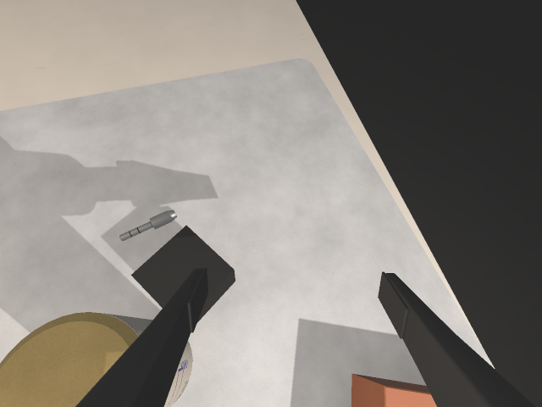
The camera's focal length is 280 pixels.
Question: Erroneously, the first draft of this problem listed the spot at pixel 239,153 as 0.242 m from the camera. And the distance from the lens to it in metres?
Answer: 0.314

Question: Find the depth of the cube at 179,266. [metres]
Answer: 0.204

